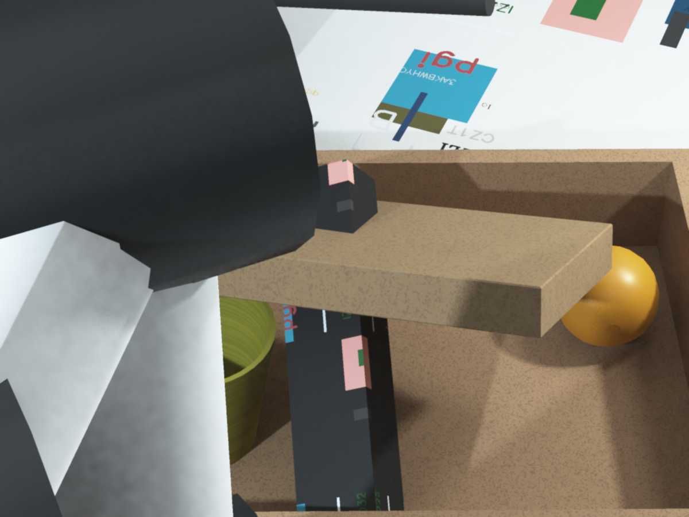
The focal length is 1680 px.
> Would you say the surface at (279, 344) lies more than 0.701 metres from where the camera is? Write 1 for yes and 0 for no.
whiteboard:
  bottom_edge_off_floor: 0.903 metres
1
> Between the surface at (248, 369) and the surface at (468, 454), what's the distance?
0.151 metres
